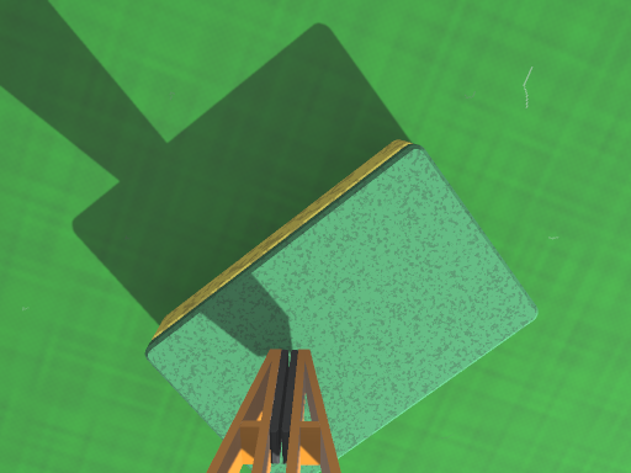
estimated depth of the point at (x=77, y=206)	0.159 m
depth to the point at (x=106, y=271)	0.164 m
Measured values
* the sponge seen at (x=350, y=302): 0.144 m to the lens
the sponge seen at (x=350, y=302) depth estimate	0.144 m
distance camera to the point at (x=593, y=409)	0.183 m
